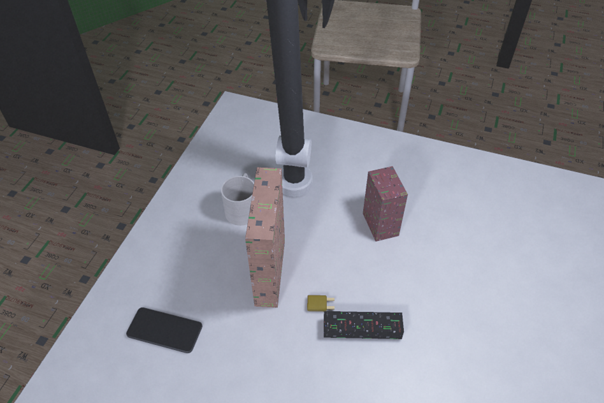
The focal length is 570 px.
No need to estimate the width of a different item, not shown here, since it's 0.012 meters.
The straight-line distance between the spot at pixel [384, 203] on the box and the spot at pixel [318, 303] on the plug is 0.27 meters.
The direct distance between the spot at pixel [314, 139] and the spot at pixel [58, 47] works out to 1.15 meters.
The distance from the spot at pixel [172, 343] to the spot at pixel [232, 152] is 0.6 meters.
